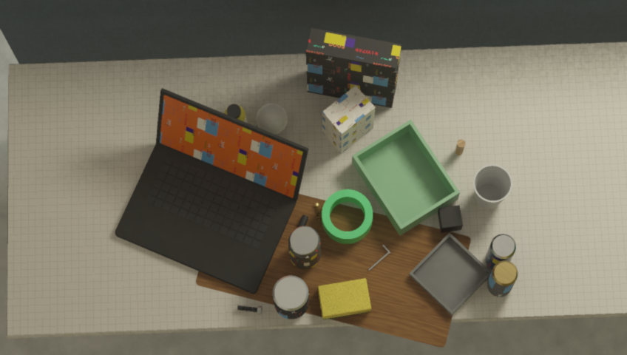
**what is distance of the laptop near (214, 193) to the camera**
3.9 m

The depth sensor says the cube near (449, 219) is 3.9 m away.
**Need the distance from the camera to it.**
3.9 m

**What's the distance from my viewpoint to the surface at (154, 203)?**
3.95 m

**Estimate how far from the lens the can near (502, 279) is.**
3.78 m

